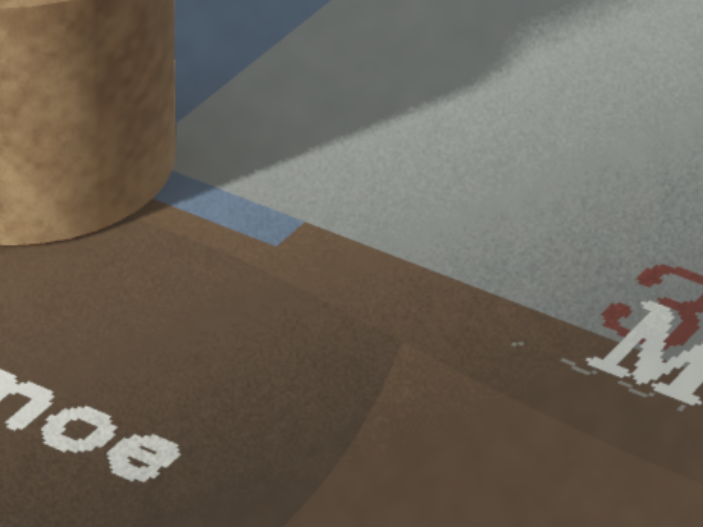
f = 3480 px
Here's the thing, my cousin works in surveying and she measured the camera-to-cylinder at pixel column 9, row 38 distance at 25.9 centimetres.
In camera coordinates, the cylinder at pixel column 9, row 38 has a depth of 25.9 centimetres.
